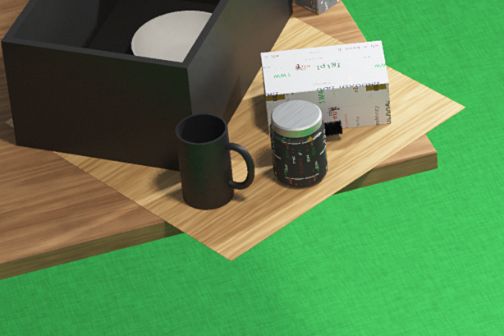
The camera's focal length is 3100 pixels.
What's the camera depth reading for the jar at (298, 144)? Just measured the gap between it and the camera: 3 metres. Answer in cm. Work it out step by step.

Depth = 300.0 cm (as stated)
So the depth is 300.0 cm.
